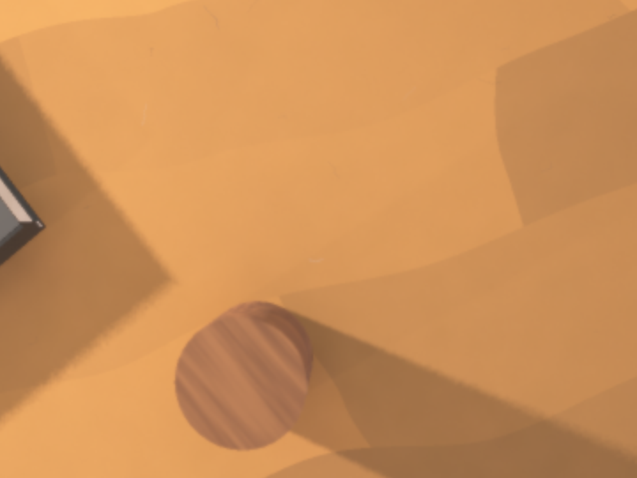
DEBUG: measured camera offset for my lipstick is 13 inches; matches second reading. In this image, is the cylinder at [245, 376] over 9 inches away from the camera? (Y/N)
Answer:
N.
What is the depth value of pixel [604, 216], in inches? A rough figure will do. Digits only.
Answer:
9
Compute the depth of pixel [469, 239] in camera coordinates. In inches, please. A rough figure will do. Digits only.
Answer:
9
